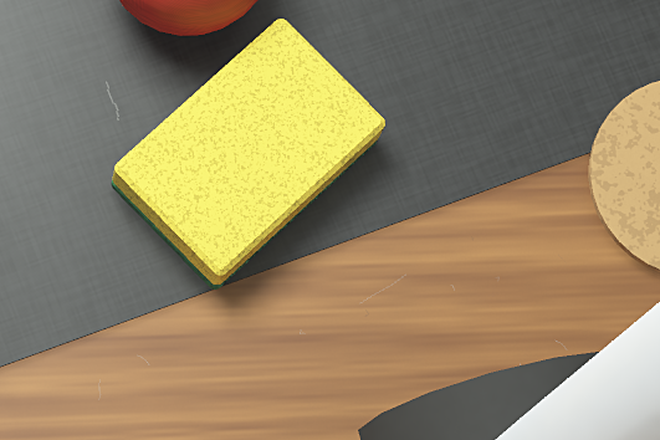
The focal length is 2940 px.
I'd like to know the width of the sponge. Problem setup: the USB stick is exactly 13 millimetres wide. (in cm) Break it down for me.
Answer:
Distance from the camera ≈ 115.8 cm
Endpoints: (194, 95), (301, 211)
Size in the image = √((301 − 194)² + (211 − 95)²) = 158 px
True size = distance from the camera × size in the image ÷ focal length = 115.8 × 158 ÷ 2940 = 6.2 cm
